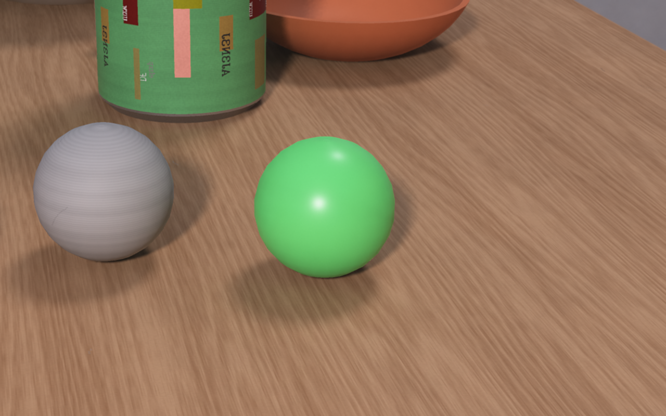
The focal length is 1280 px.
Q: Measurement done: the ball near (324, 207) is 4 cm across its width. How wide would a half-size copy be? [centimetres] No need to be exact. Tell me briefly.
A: Going by the figure you gave, it's 2 cm.
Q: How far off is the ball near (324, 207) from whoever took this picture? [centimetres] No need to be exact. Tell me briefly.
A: 35 cm from the camera.
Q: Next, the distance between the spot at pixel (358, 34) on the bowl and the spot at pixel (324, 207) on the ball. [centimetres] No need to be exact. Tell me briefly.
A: Straight line: 21 cm.
